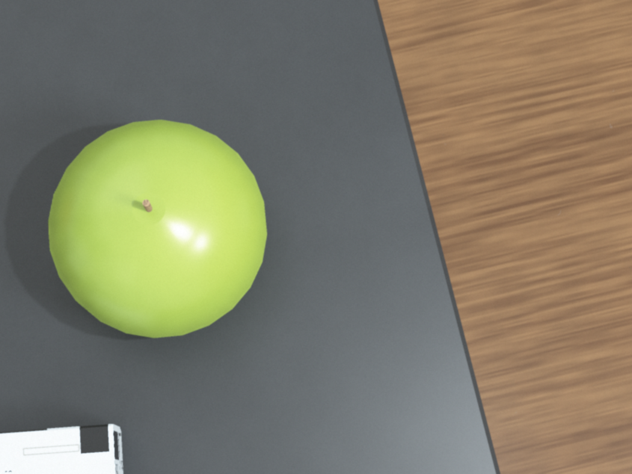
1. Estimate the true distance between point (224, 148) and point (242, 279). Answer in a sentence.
Going straight from point (224, 148) to point (242, 279) covers 0.048 m.
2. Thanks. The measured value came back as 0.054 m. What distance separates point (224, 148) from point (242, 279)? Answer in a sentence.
Going straight from point (224, 148) to point (242, 279) covers 0.054 m.
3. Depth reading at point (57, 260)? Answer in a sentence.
Relative to the camera, point (57, 260) sits at a depth of 0.599 m.
